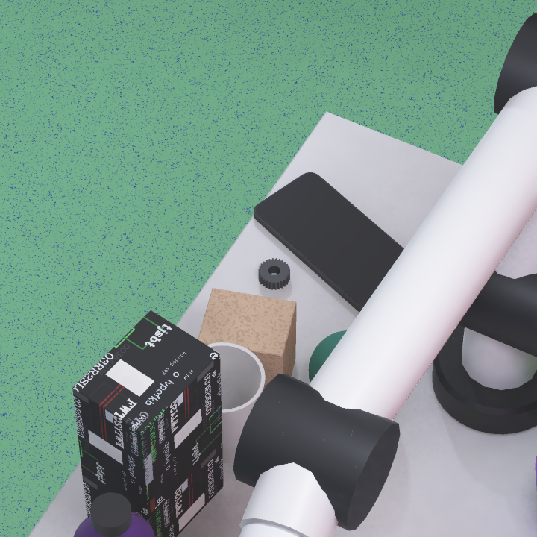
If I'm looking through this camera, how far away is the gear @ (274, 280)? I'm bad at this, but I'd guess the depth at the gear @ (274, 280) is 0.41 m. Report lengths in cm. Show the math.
Physical size ≈ 2.7 cm
Edges: (258, 274), (289, 274)
Size in pixels = 289 - 258 = 31 px
Focal length ≈ 2320 px
Distance from the camera = focal length × physical size / size in pixels = 2320 × 2.7 / 31 = 202.1 cm
